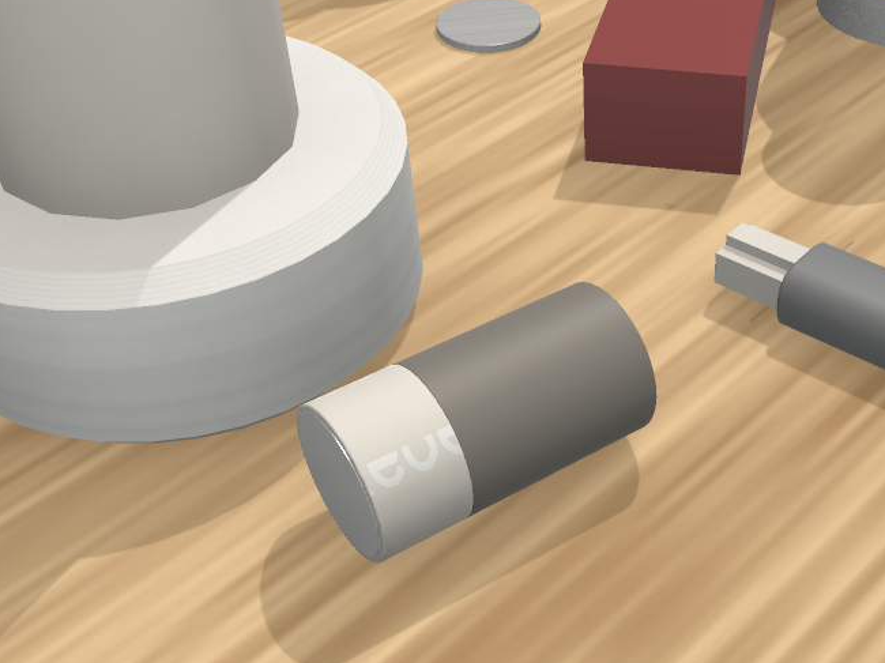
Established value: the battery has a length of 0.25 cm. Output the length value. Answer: That 0.25 cm doesn't fit this picture. I'd estimate 5 cm.
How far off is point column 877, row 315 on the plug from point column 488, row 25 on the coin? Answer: 15 cm
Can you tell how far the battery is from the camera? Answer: 20 cm
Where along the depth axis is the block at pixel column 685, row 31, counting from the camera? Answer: 29 cm
